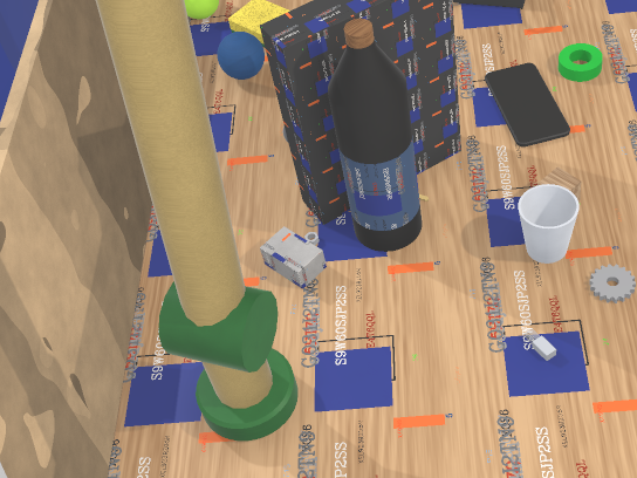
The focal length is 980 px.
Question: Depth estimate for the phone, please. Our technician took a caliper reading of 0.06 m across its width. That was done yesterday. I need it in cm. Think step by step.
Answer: Real size = 6.0 cm, as given
Edge pixels: (502, 116), (550, 92)
Size in the image = sqrt((550 - 502)^2 + (116 - 92)^2) = 54 px
Depth = focal length * real size / size in the image = 980 * 6.0 / 54 = 108.9 cm
